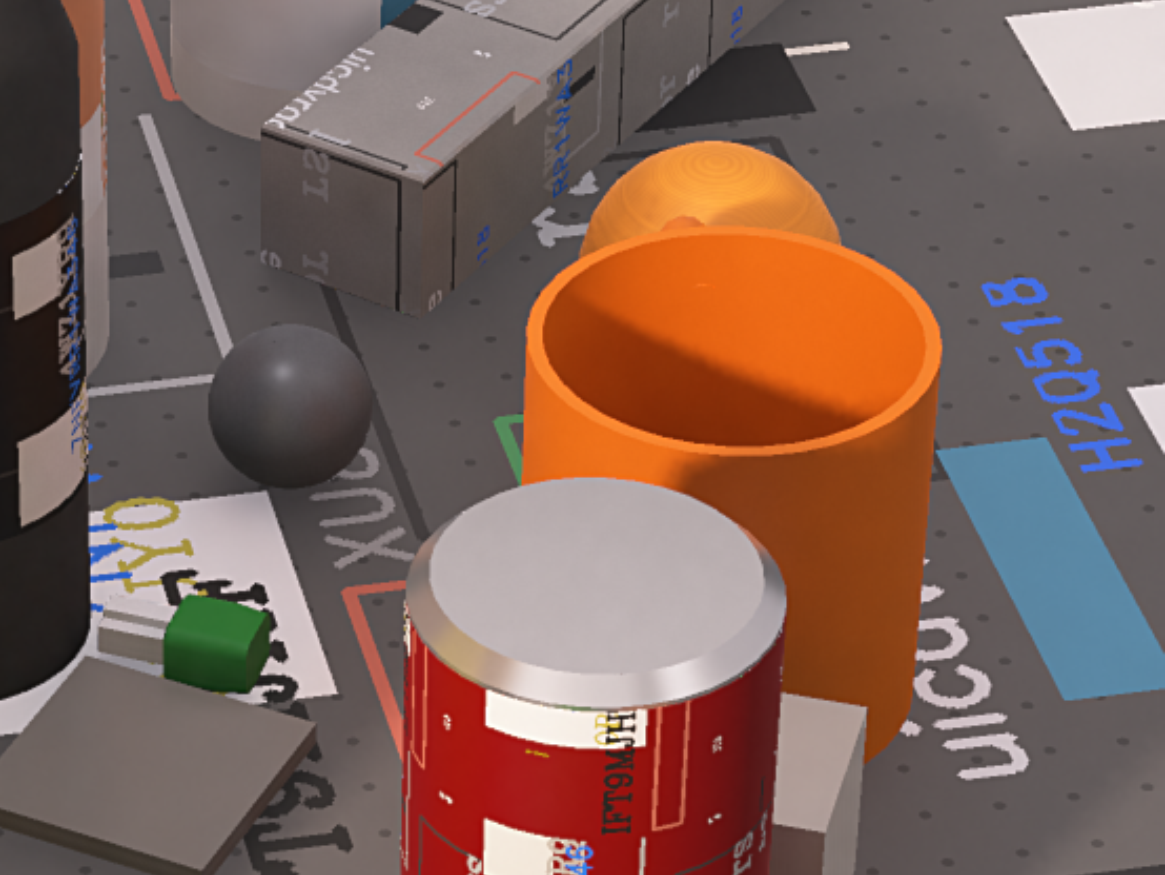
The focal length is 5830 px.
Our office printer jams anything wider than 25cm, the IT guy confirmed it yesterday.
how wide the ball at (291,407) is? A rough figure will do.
3cm
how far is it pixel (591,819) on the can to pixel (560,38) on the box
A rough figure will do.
36cm
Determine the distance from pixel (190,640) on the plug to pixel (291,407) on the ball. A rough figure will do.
7cm
